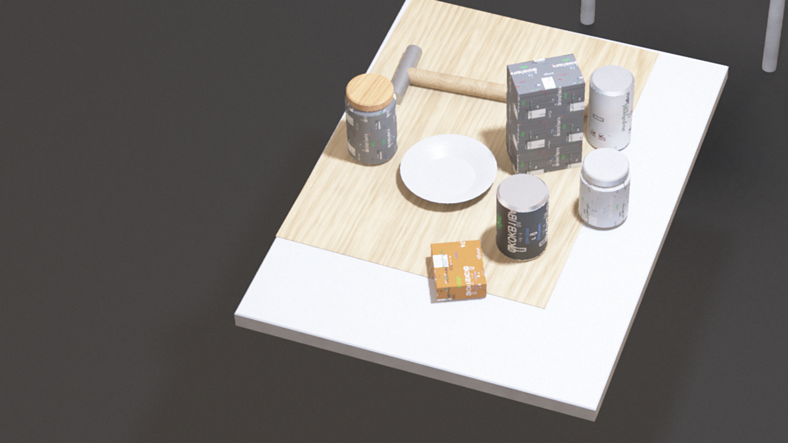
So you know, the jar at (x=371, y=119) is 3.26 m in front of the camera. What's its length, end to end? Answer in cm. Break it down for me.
Depth: about 326.0 cm (from the question)
Edges: (369, 73), (372, 163)
Size in the image = sqrt((372 - 369)^2 + (163 - 73)^2) = 90 px
Focal length: about 2200 px
Physical size = depth * size in the image / focal length = 326.0 * 90 / 2200 = 13.3 cm
